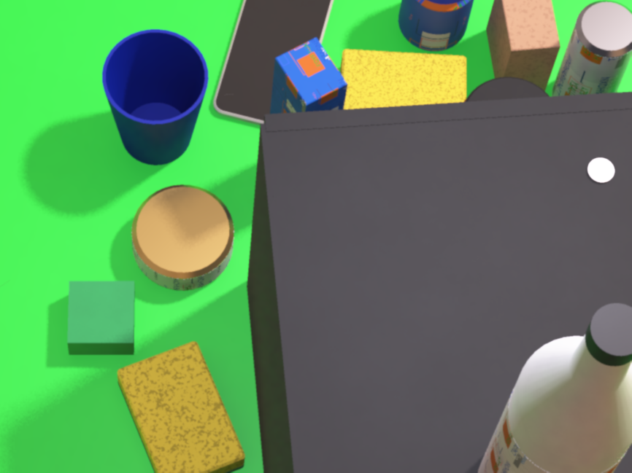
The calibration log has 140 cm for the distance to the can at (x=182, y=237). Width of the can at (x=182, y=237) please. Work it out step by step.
Depth = 140.0 cm, as given
Endpoints: (131, 237), (233, 237)
Apparent size = 233 − 131 = 102 px
Focal length ≈ 2200 px
Actual size = depth × apparent size ÷ focal length = 140.0 × 102 ÷ 2200 = 6.5 cm
